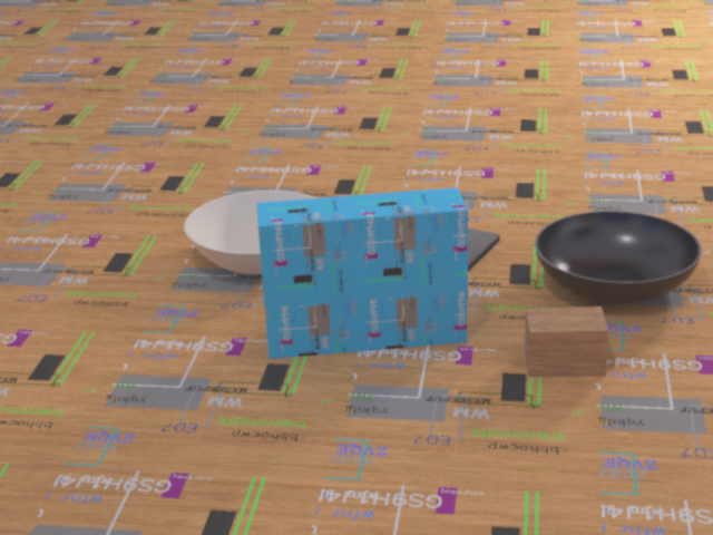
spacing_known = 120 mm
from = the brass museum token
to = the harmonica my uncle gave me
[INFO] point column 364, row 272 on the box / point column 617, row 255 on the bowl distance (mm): 374
